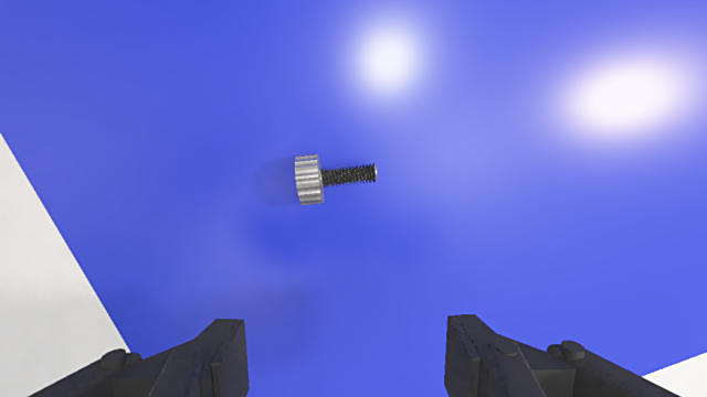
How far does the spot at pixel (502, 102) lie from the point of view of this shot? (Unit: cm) 13.2 centimetres
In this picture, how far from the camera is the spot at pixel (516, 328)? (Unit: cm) 14.9 centimetres
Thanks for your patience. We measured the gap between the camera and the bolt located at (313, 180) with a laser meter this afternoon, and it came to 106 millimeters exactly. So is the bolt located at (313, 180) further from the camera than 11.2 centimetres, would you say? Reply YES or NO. NO
